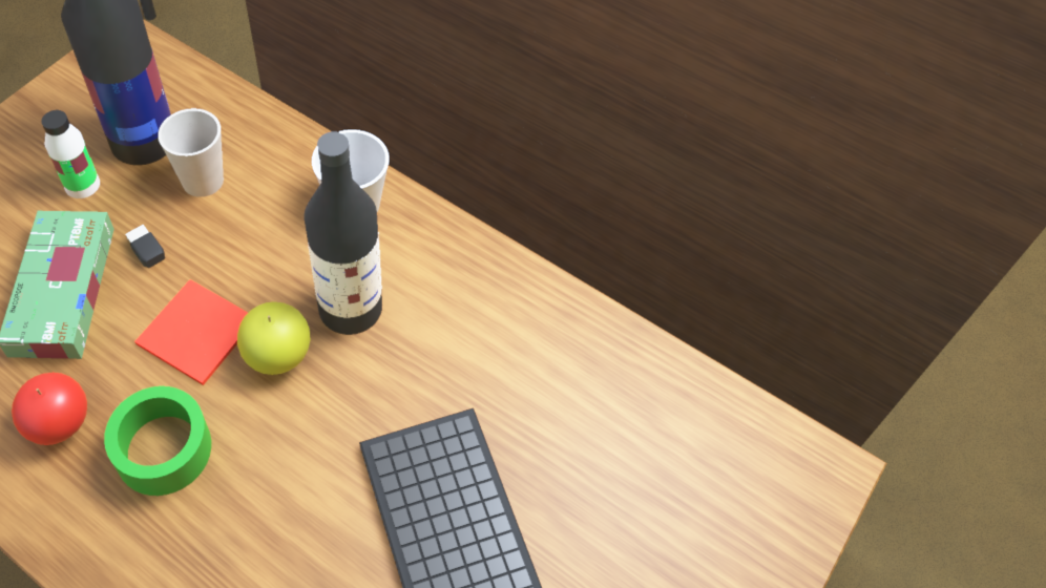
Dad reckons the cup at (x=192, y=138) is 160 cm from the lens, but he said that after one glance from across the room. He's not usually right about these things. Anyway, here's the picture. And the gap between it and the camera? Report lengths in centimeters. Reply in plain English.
Roughly 130.5 cm from the viewpoint.
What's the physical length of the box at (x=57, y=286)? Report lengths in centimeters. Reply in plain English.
Estimated 18.5 cm.
